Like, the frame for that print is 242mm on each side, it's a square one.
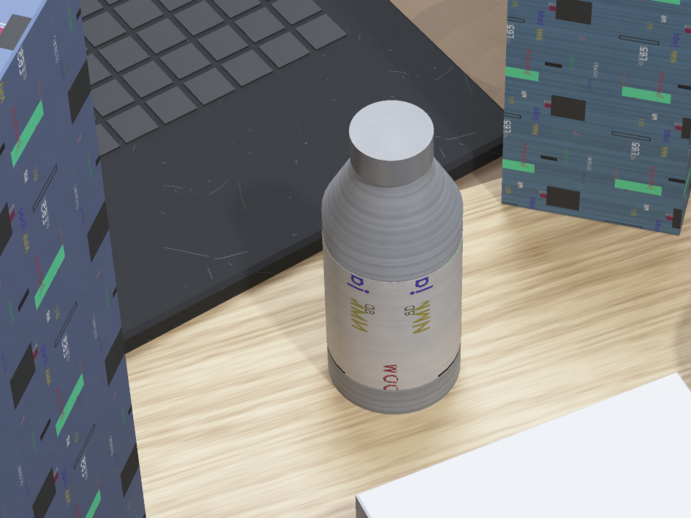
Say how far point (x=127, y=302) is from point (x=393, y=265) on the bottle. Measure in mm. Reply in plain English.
I'd say 138 millimeters.
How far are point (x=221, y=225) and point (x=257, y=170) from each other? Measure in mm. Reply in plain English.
About 33 millimeters.
